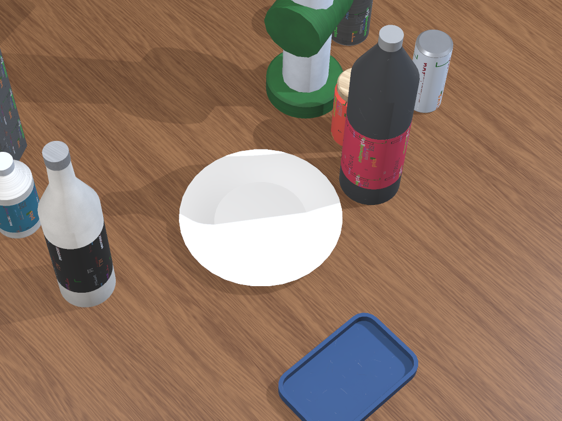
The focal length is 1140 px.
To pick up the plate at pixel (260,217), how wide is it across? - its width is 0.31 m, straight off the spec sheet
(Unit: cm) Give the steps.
Actual size ≈ 31.0 cm, as given
So the width is 31.0 cm.
